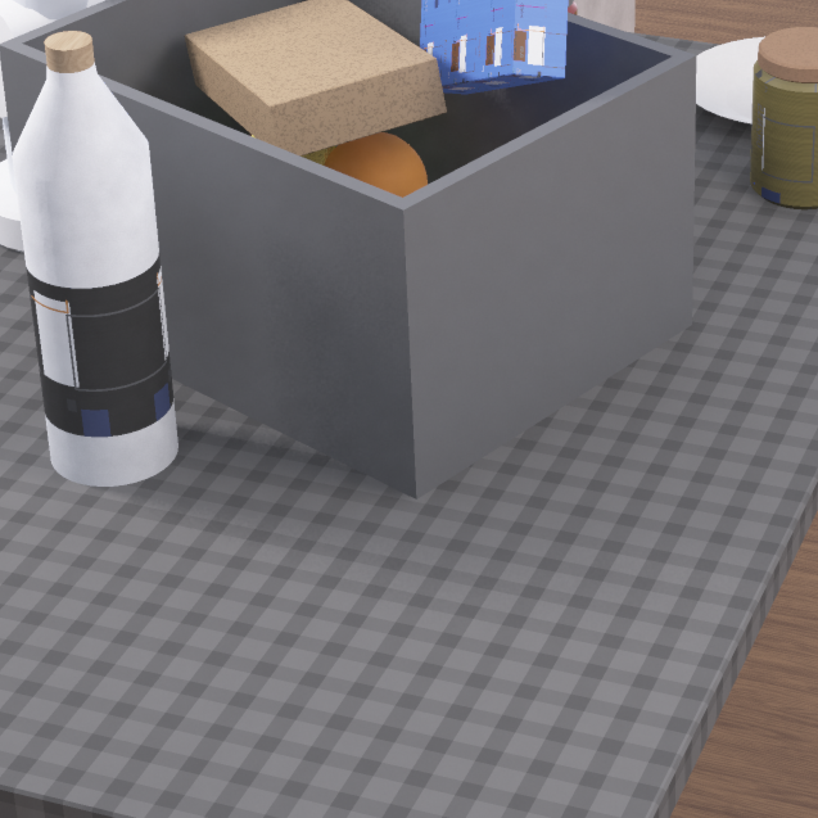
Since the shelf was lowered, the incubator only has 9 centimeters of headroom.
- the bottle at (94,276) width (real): 9 centimeters
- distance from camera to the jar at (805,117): 208 centimeters
